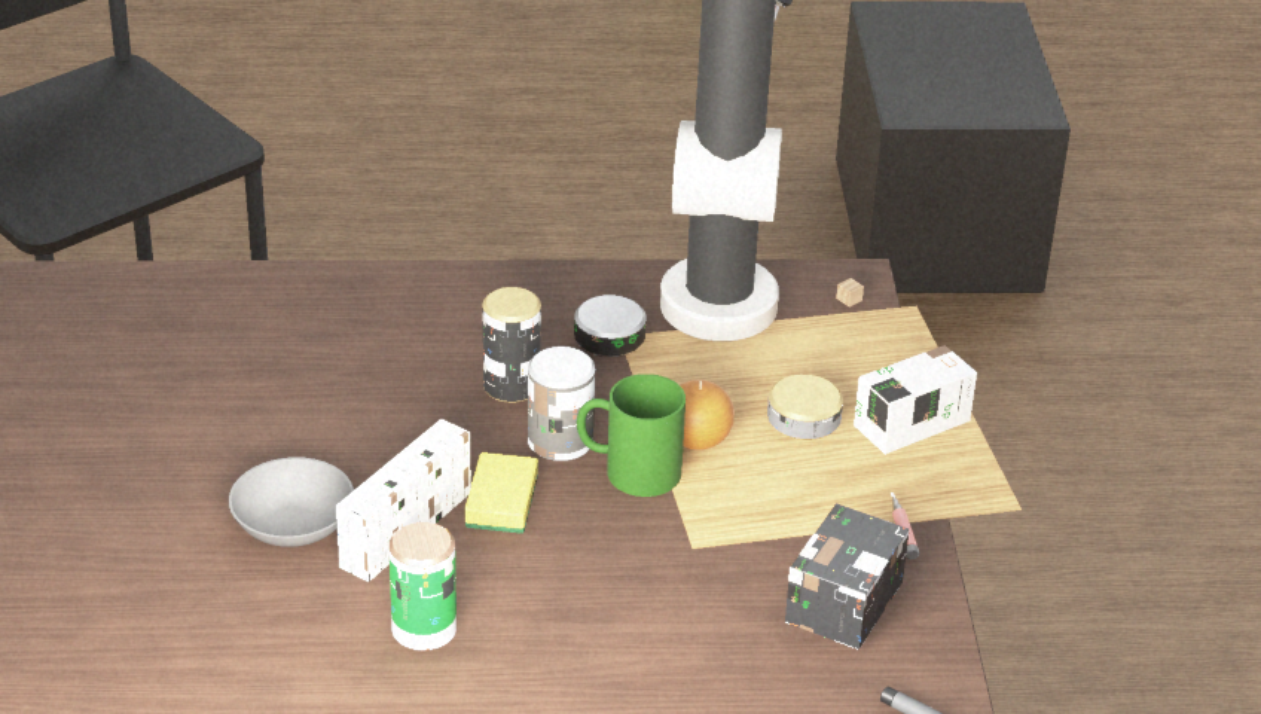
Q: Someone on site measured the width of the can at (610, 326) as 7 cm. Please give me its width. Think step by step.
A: Actual span = 7.0 cm (given)
Answer: 7.0 cm
